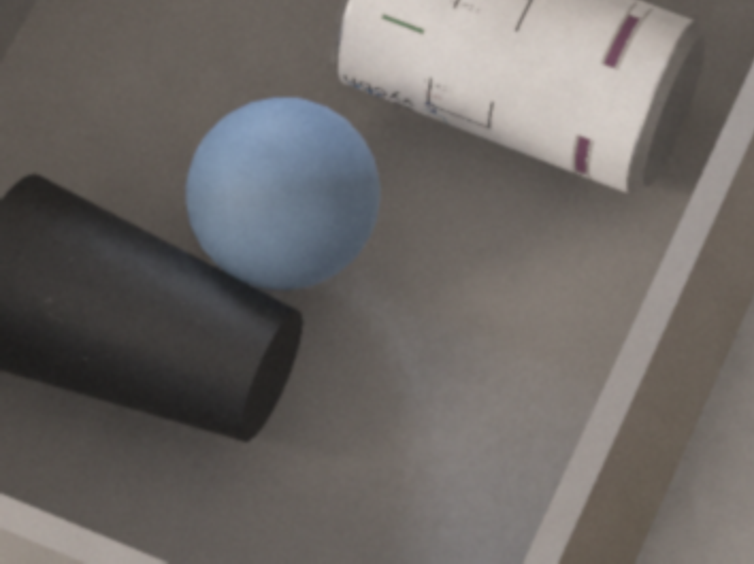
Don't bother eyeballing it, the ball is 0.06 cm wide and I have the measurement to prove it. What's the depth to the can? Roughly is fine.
About 1.17 metres
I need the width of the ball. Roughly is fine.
About 0.06 metres, going by the photo. Is 0.06 cm a typo?
